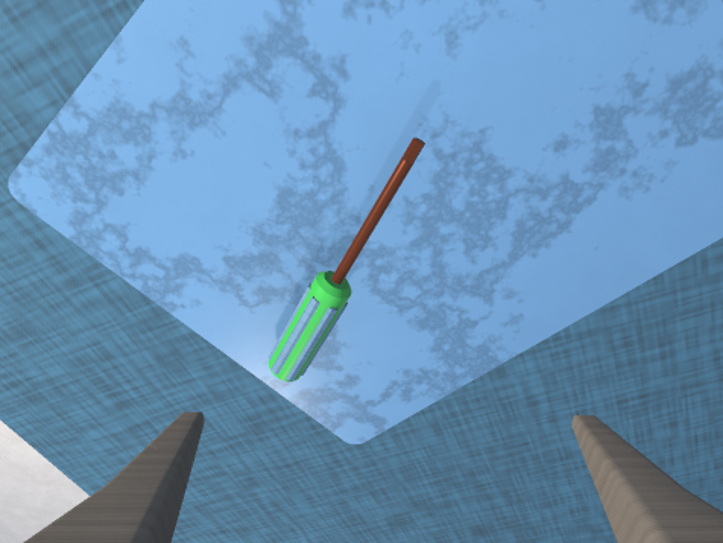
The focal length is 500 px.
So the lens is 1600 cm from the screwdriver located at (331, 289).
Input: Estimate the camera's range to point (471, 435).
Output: The camera is 33.1 cm from point (471, 435).
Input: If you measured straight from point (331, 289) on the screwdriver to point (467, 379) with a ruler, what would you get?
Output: Just about 11.3 cm.
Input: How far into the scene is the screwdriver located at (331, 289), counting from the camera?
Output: 1600 cm can't be right. It looks like about 24.5 cm.
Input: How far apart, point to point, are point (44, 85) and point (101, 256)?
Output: ~8.5 cm
